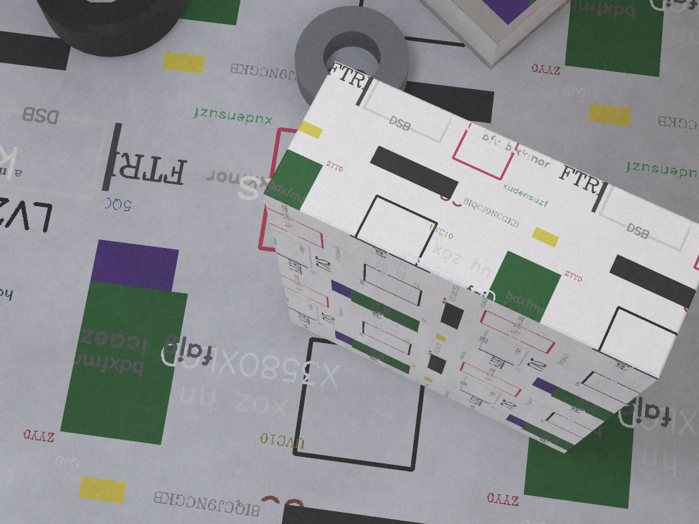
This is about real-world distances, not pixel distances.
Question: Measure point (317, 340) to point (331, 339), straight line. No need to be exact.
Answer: Around 0.01 metres

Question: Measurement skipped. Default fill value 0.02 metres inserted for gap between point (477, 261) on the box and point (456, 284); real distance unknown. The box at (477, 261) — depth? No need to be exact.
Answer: Around 0.45 metres

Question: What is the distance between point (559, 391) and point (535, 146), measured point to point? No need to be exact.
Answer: Around 0.2 metres

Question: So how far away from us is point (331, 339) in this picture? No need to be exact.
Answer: Around 0.65 metres

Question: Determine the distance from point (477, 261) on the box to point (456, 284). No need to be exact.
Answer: Around 0.01 metres

